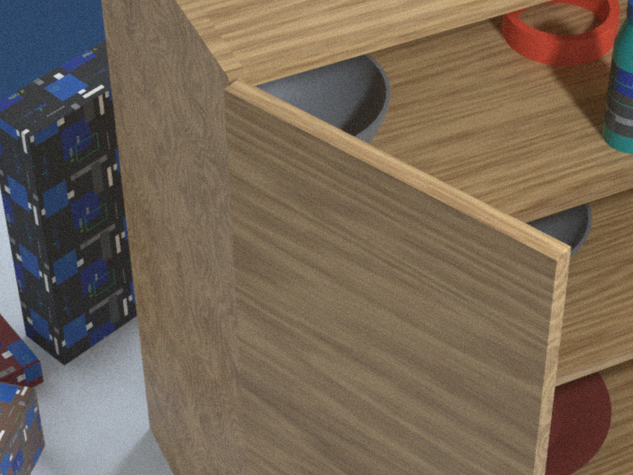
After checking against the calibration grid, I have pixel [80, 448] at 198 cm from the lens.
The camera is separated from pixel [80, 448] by 198 cm.
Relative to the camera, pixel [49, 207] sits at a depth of 192 cm.
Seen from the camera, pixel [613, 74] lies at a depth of 156 cm.
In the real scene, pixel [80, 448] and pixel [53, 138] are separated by 35 cm, point to point.
